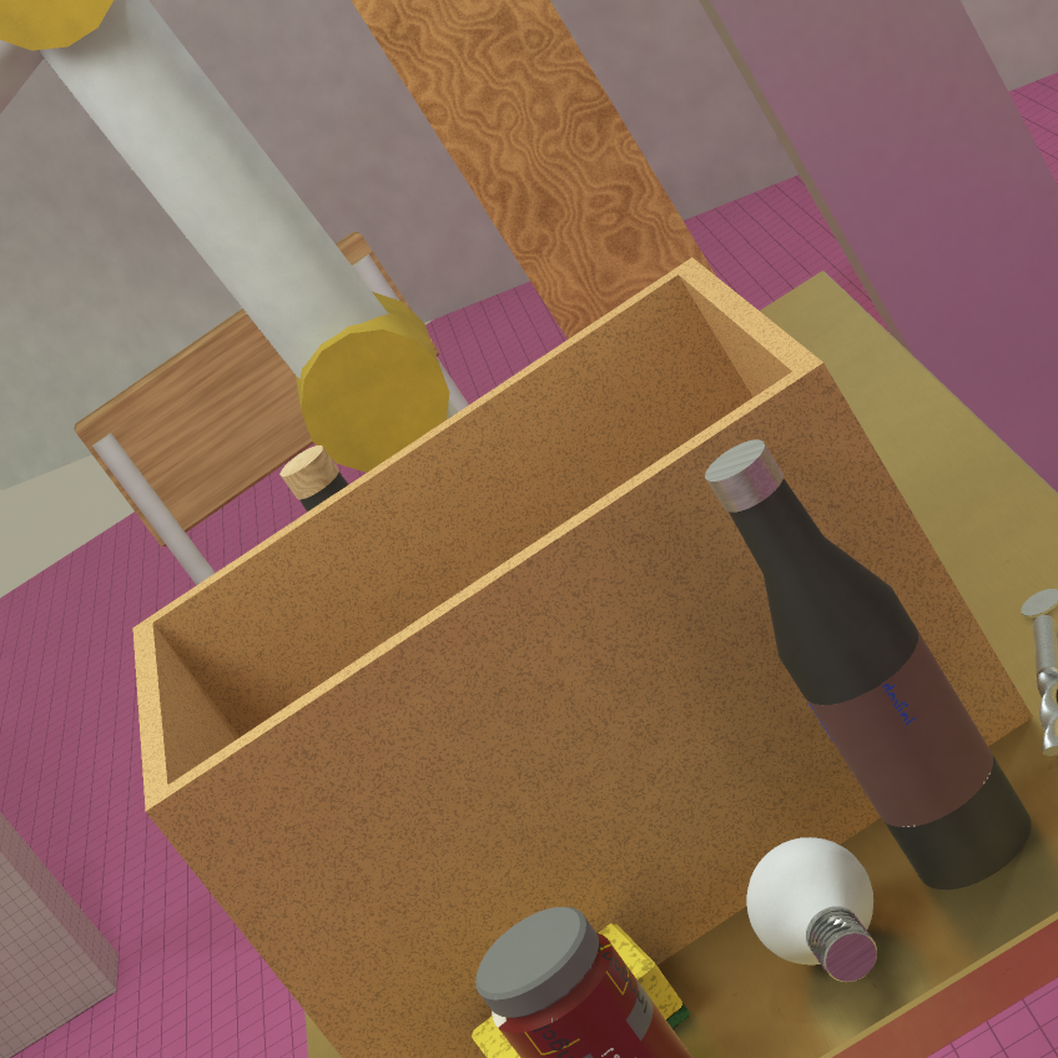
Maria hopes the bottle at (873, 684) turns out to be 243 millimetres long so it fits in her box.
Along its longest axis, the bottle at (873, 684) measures 236 millimetres.
